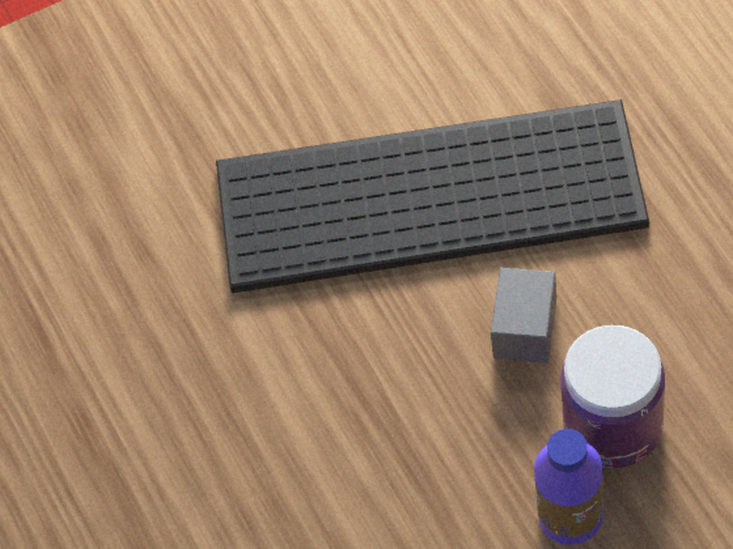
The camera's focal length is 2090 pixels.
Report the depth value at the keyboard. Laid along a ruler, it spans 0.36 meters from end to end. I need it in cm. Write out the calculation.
Physical size ≈ 36.0 cm (as stated)
Endpoints: (222, 227), (635, 162)
Size in pixels = √((635 - 222)² + (227 - 162)²) = 418 px
Distance from the camera = focal length × physical size / size in pixels = 2090 × 36.0 / 418 = 180.0 cm
